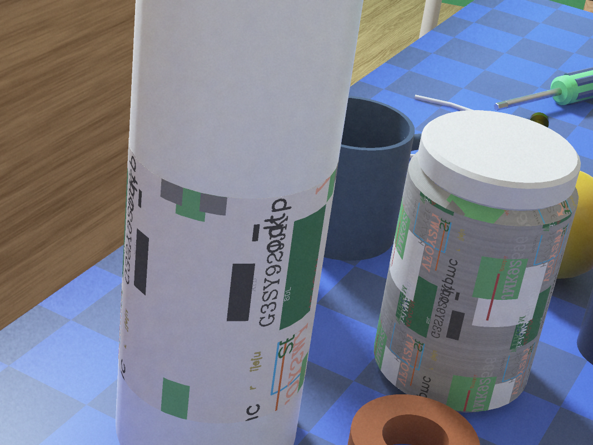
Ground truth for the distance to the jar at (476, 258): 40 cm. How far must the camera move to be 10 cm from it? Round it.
That would be 30 cm.

